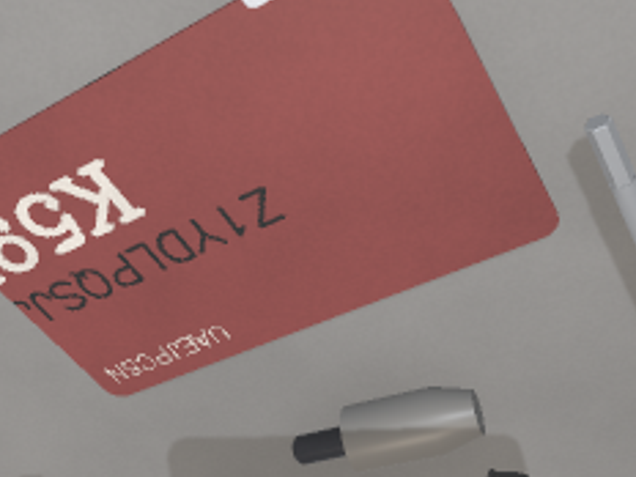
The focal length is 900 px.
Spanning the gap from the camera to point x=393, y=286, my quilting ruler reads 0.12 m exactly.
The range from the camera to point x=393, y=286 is 0.12 m.
